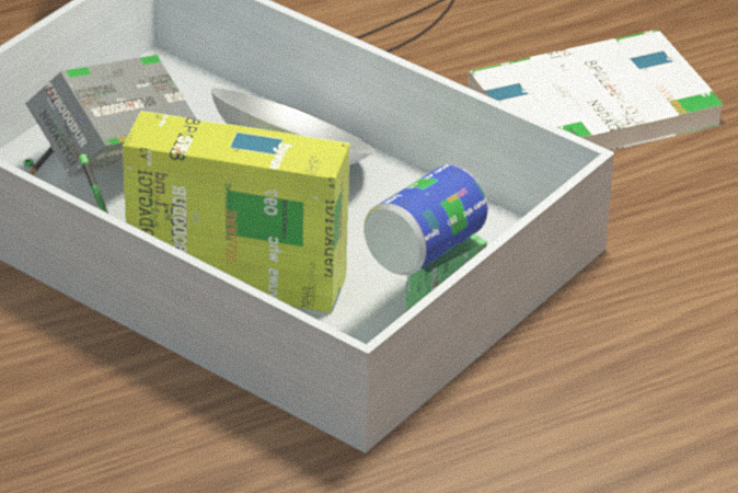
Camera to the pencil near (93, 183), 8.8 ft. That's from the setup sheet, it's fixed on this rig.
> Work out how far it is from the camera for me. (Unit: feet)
8.8 ft
